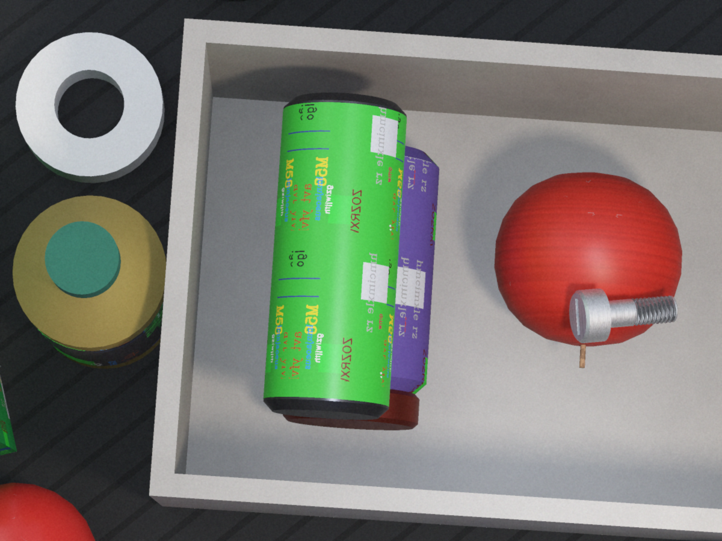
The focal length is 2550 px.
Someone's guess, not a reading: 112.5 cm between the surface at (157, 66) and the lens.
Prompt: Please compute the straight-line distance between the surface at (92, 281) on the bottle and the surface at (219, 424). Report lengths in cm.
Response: 15.4

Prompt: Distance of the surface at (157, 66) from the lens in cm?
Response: 119

